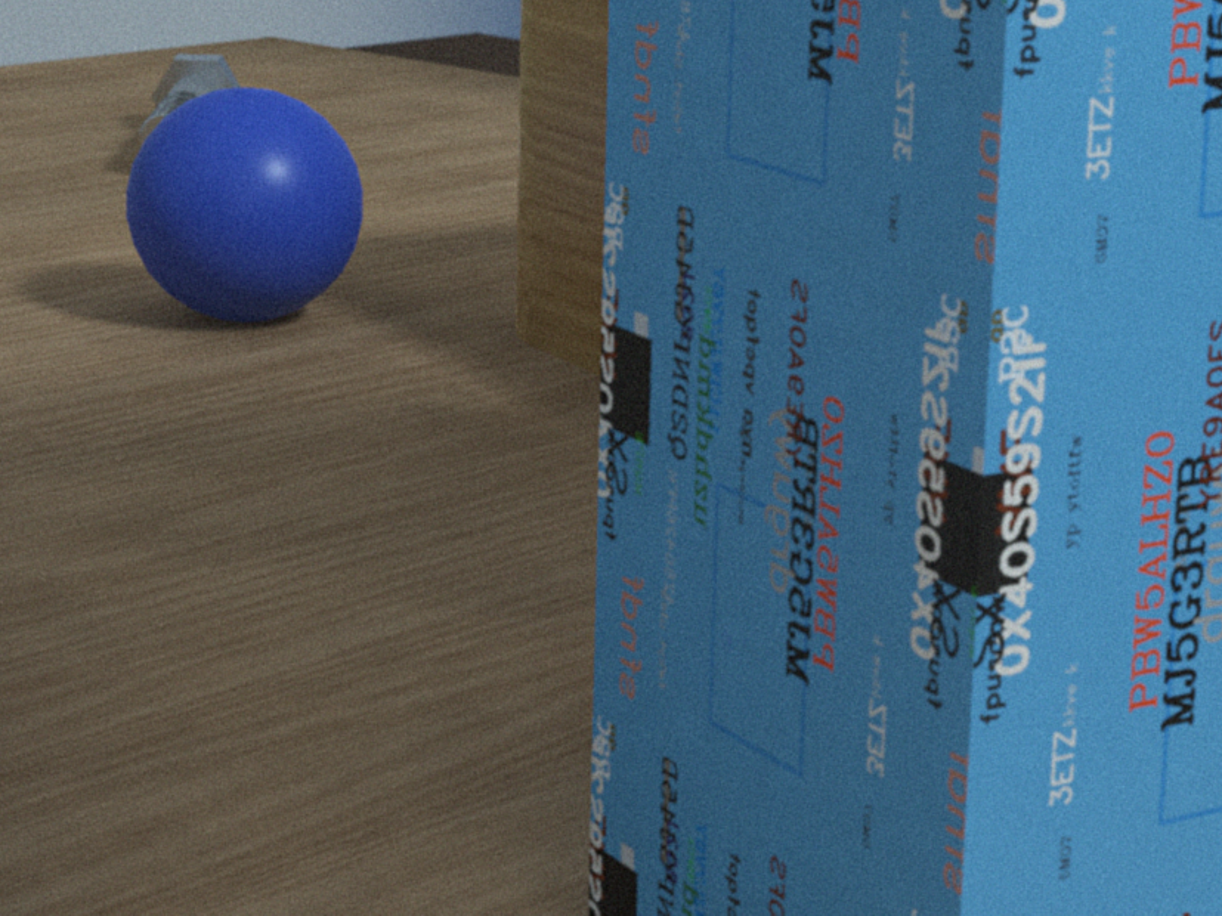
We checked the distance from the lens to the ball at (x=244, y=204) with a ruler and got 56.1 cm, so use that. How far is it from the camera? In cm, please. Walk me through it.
Distance = 56.1 cm (your figure)
Answer: 56.1 cm
